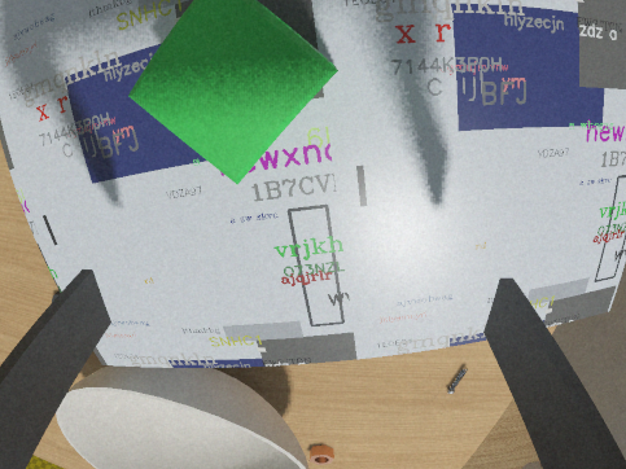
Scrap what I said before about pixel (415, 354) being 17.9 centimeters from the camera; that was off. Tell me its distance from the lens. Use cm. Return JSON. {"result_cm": 22.8}
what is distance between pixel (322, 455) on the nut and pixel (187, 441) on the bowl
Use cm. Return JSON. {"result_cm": 11.6}
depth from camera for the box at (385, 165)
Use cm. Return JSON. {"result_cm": 11}
